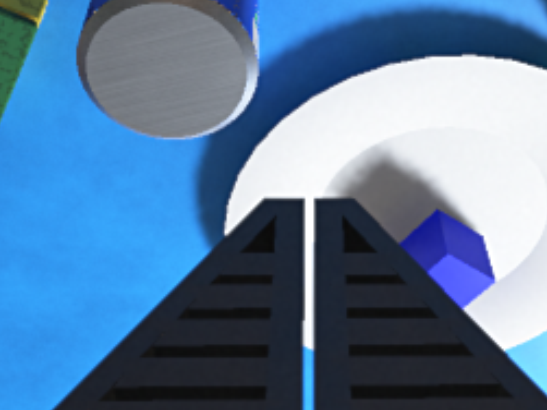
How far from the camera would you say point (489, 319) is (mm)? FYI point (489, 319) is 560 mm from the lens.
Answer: The camera is 560 mm from point (489, 319).
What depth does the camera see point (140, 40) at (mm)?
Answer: 303 mm from the camera.
